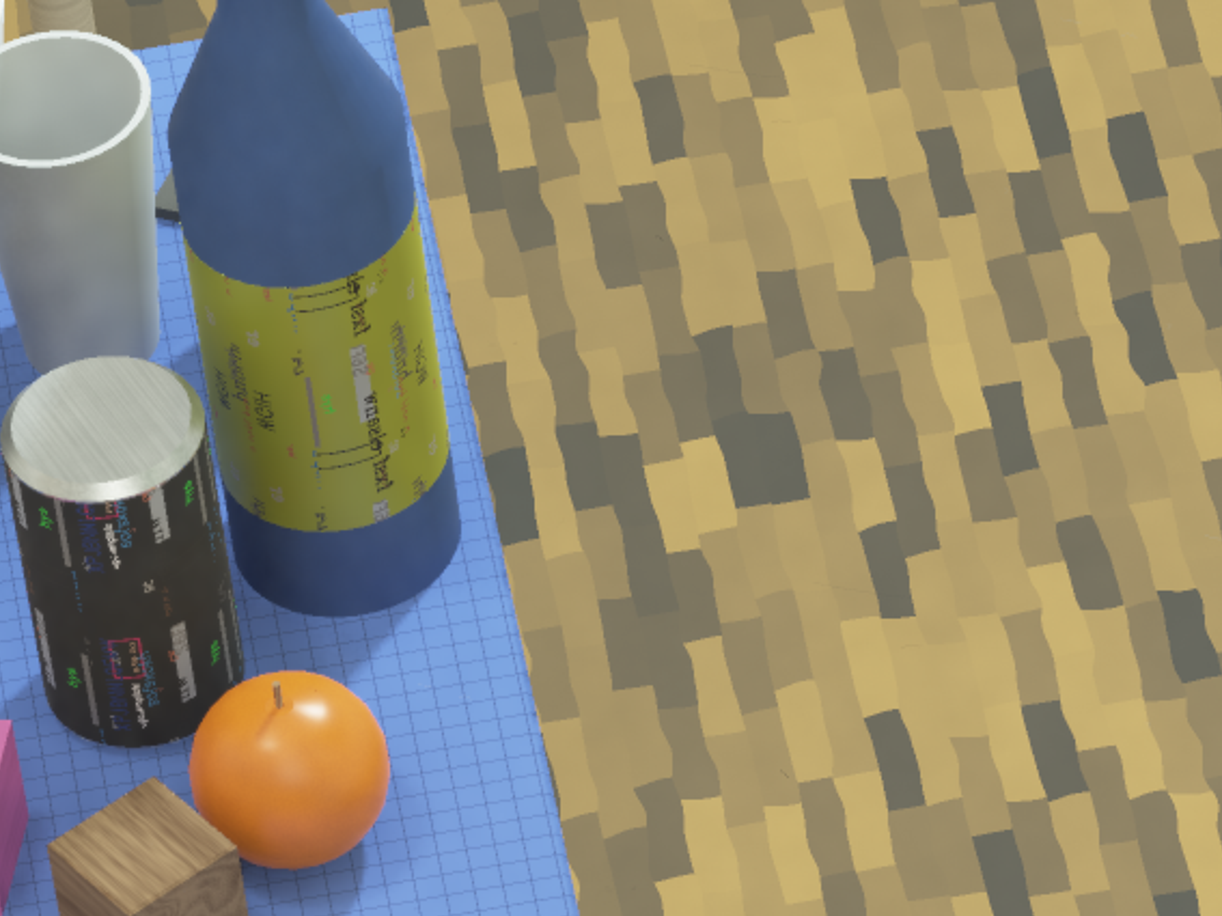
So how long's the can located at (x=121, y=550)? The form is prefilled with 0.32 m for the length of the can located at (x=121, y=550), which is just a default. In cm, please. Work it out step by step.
Depth ≈ 355.0 cm
Opposite edges: (90, 358), (158, 746)
Apparent size = √((158 - 90)² + (746 - 358)²) = 394 px
Focal length ≈ 11010 px
Real size = depth · apparent size / focal length = 355.0 · 394 / 11010 = 12.7 cm
